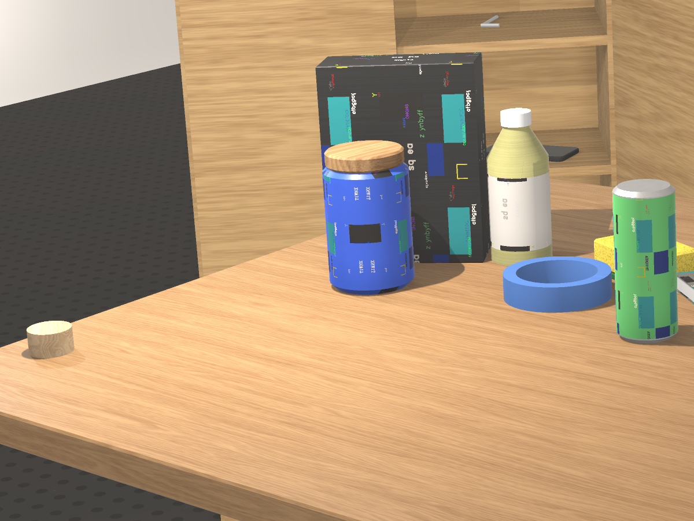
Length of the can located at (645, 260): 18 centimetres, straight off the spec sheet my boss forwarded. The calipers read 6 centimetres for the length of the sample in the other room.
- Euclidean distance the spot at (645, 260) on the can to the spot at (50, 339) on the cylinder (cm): 68
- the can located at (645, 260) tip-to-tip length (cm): 18
